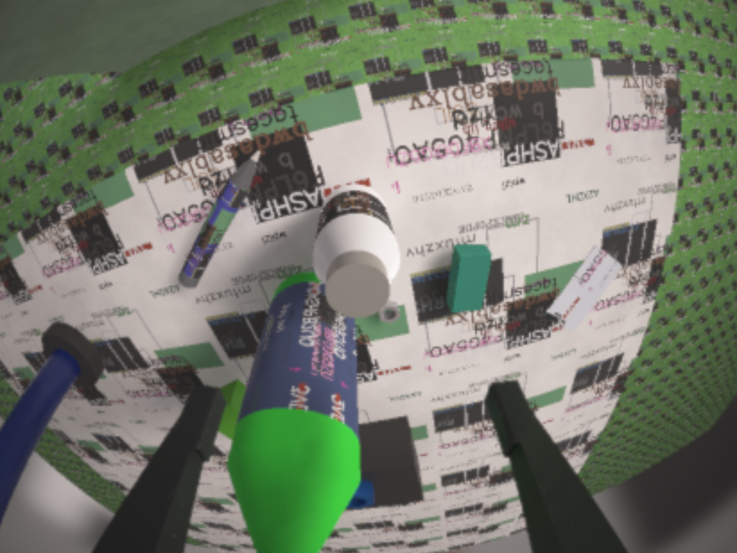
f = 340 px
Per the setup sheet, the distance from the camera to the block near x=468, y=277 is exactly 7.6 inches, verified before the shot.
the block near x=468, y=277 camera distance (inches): 7.6
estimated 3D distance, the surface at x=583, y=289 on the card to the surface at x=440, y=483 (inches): 11.4
